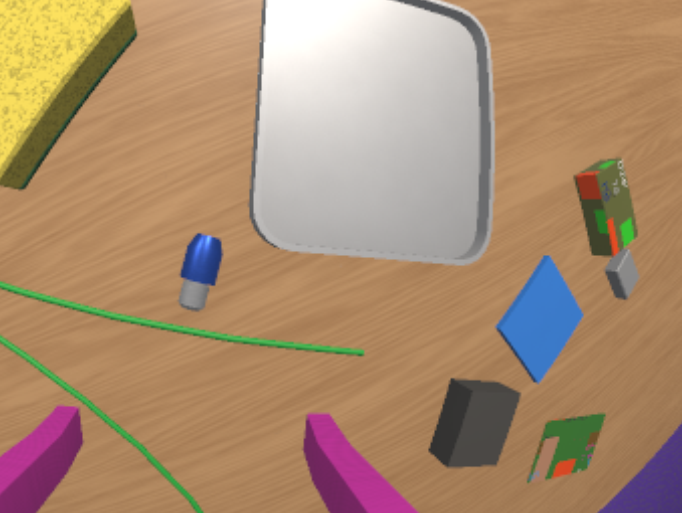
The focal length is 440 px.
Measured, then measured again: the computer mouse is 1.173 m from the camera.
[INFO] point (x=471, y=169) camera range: 0.256 m
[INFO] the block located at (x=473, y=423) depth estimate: 0.246 m
